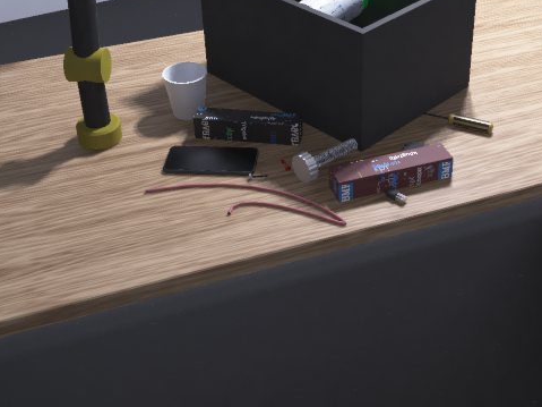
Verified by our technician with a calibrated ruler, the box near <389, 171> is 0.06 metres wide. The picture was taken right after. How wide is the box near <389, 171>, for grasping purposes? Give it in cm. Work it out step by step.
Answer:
Real span = 6.0 cm, as given
So the width is 6.0 cm.
